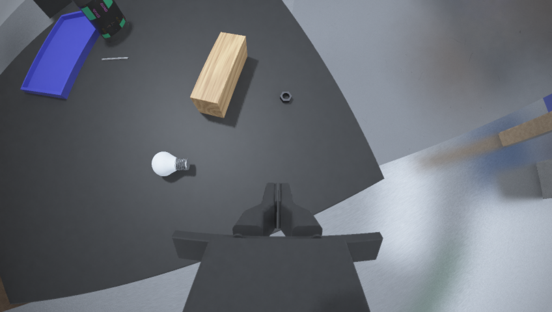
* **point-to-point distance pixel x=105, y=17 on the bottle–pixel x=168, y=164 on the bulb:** 269 mm
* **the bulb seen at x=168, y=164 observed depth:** 230 mm
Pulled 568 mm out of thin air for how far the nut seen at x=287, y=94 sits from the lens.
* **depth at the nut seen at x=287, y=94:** 277 mm
